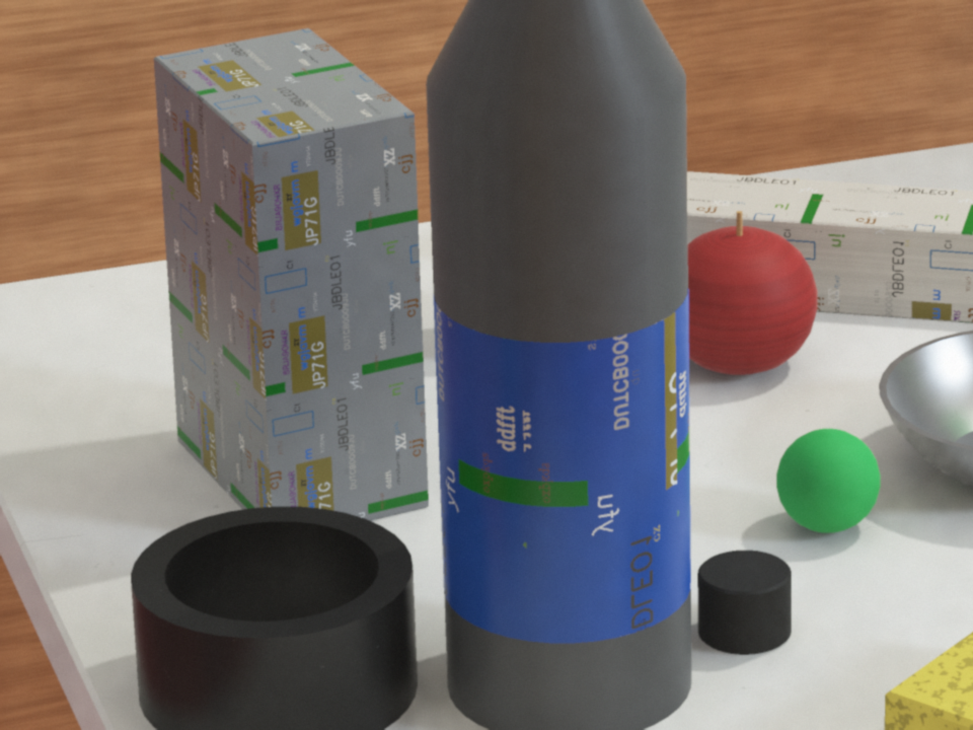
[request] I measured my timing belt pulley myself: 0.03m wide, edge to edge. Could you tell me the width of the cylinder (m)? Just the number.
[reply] 0.03
